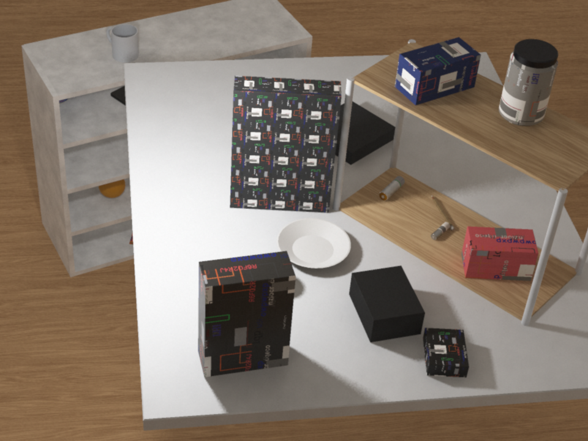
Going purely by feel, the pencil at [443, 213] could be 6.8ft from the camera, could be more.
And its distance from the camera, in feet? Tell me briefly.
It's about 7.4ft away.

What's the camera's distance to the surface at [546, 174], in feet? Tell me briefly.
It's about 6.2ft away.

